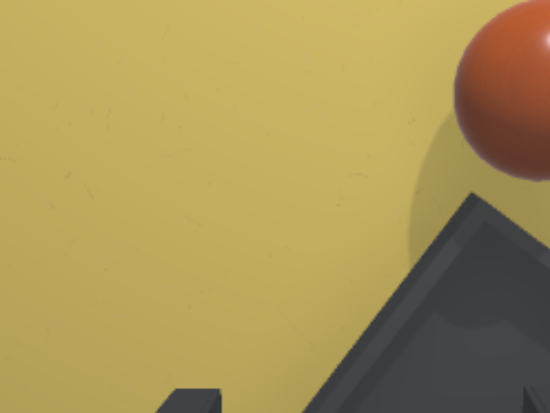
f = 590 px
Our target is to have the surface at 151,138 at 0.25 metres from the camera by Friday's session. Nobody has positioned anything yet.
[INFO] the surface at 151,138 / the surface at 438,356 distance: 0.17 metres
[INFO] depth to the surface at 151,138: 0.29 metres
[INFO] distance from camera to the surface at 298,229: 0.29 metres
